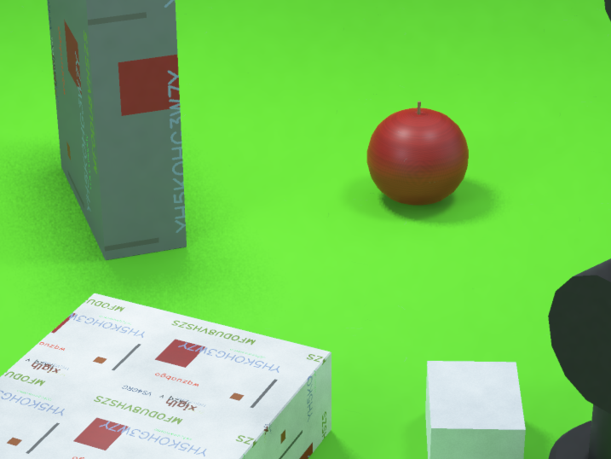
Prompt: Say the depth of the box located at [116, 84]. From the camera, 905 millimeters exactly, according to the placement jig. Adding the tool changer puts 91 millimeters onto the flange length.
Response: 905 millimeters

